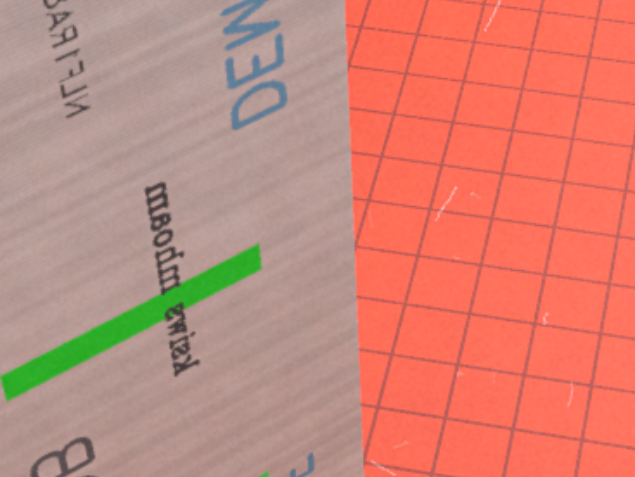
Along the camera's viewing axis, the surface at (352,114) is 472 mm out.
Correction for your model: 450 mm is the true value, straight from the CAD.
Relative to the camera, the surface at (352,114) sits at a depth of 450 mm.
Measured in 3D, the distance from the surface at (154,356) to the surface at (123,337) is 7 mm.
